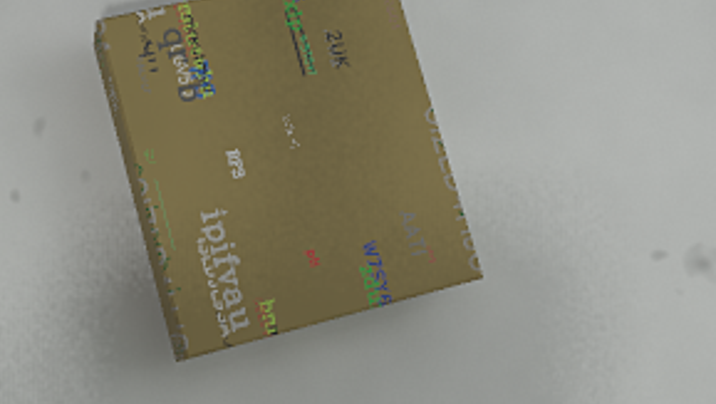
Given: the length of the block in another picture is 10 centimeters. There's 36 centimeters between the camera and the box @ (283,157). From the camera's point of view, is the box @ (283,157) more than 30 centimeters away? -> yes
